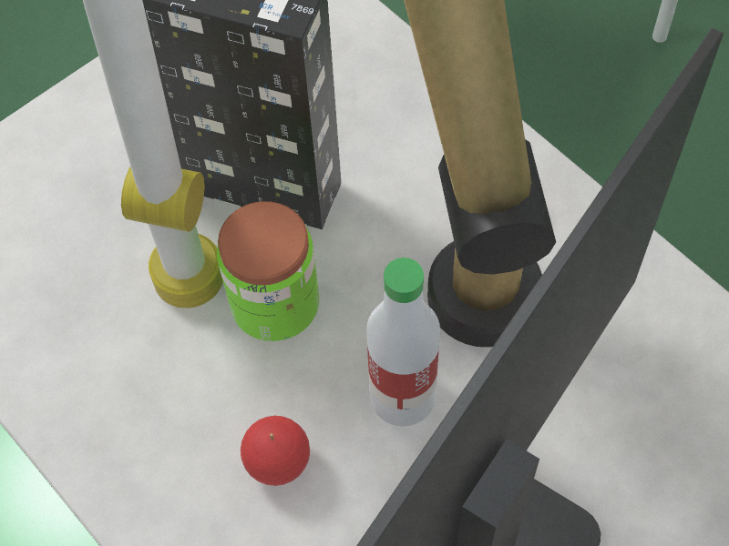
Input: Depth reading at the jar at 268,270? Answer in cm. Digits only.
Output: 105.2
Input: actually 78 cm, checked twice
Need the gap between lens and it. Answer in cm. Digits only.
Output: 78
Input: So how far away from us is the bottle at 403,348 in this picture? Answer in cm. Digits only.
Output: 72.7
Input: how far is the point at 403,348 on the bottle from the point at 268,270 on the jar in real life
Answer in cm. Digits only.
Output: 10.9
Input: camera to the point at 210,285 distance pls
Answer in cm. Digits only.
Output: 85.7
